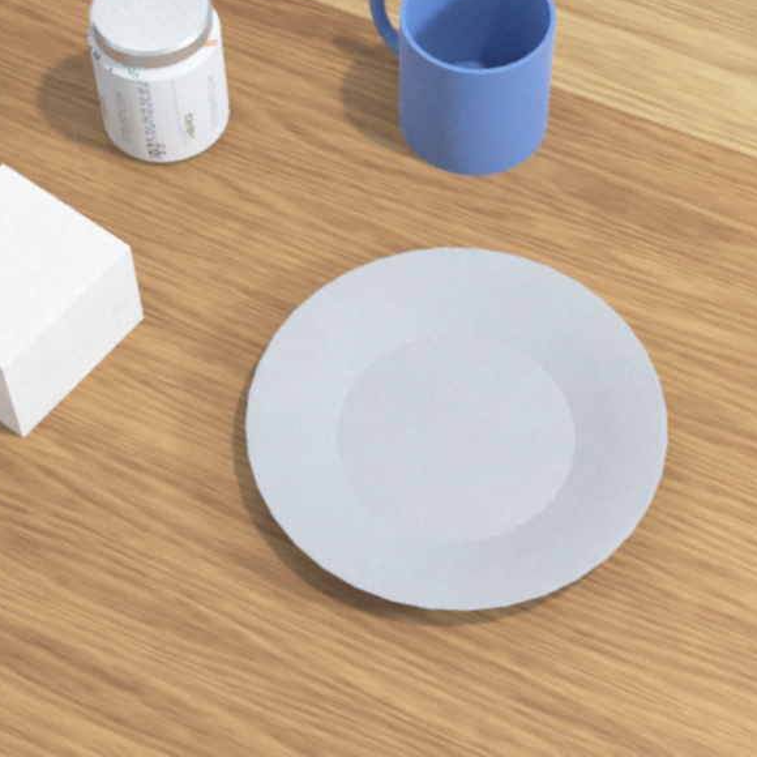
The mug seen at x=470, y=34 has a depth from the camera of 1213 mm.
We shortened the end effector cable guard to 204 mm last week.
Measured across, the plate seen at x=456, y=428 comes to 223 mm.
